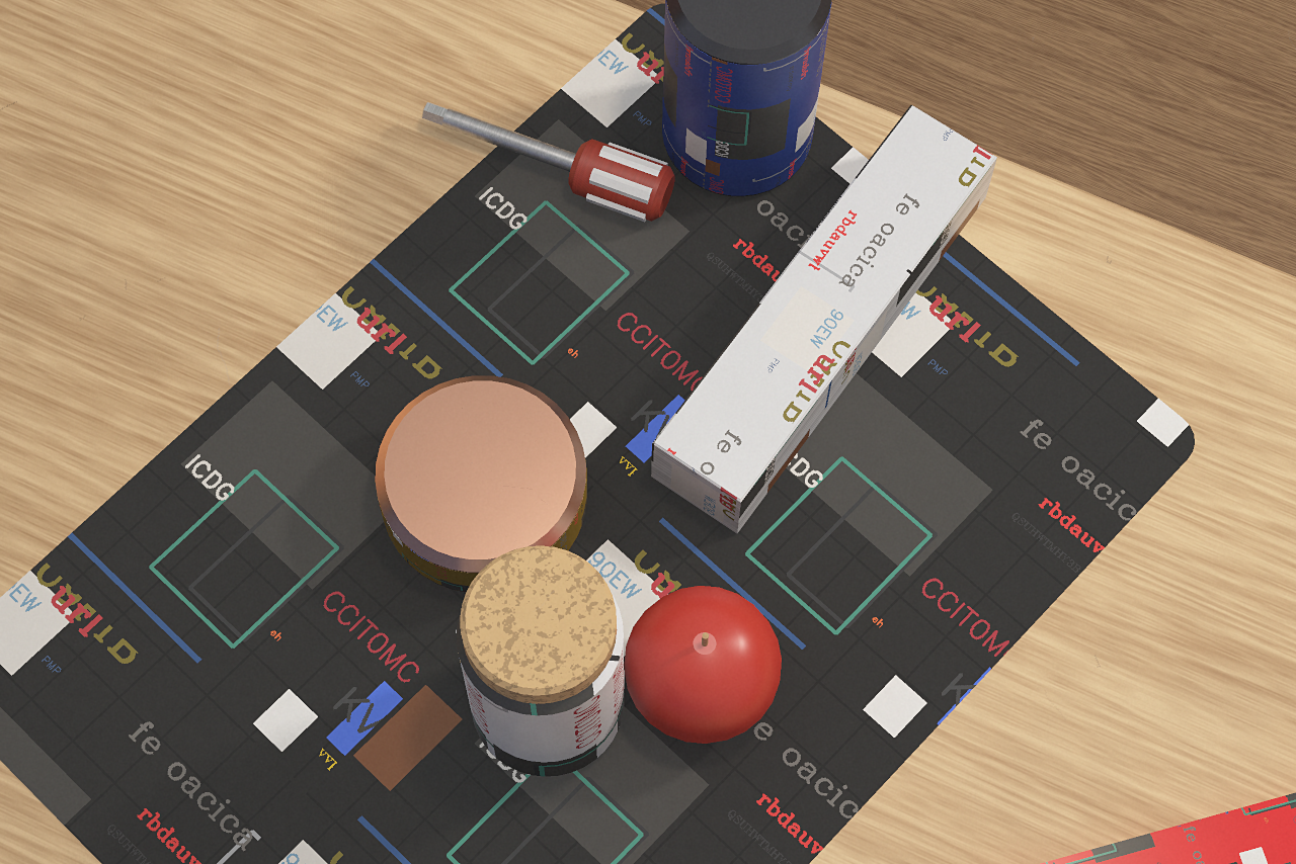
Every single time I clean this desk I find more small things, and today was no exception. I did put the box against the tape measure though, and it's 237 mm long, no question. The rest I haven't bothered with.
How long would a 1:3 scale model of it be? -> 79 mm
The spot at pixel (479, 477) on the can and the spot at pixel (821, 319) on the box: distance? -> Approximately 189 mm
